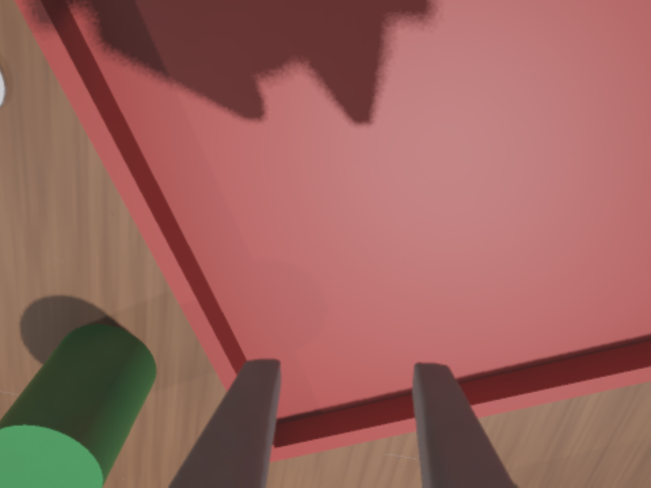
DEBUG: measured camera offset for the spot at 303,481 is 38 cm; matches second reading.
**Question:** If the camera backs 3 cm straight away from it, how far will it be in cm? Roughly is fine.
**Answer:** 41 cm

